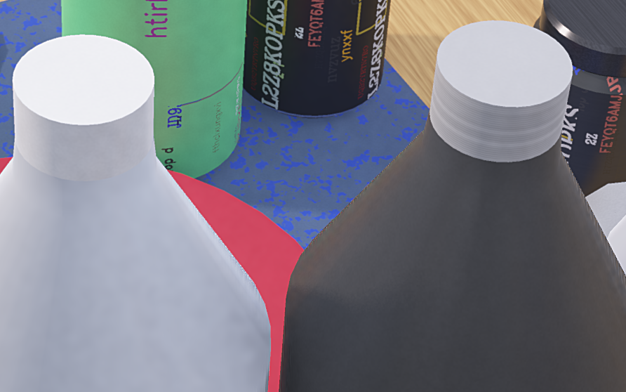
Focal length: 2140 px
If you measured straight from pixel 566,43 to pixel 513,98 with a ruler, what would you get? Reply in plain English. That's roughly 15 inches.
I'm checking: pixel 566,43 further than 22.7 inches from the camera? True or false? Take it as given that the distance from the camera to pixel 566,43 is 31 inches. True.
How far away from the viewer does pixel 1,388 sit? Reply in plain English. Depth: 17.6 inches.
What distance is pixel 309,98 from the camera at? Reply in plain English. 34 inches.
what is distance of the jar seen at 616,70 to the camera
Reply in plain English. It's 30.9 inches away.
